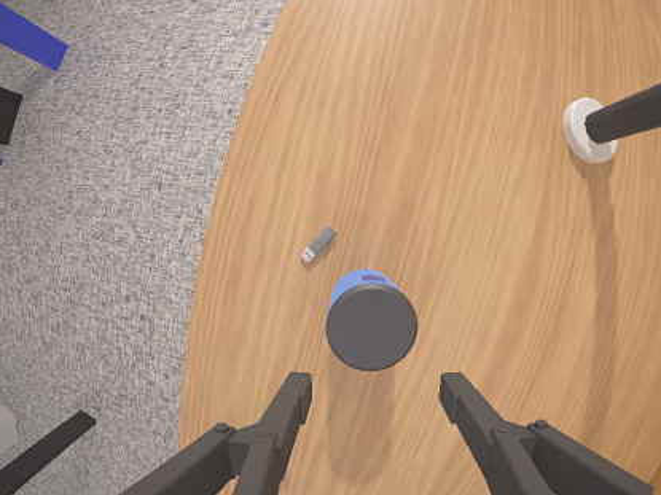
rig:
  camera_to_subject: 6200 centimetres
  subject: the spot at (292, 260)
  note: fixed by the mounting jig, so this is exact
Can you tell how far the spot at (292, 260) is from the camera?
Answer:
It looks closer to 36.4 centimetres, so I'd double-check that 6200 centimetres.
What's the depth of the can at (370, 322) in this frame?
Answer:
25.2 centimetres
